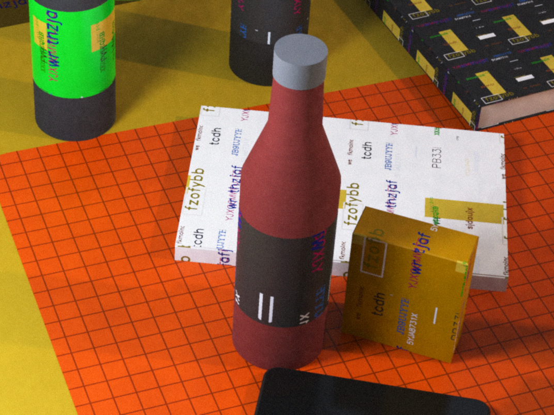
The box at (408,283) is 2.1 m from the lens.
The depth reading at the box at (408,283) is 2.1 m.
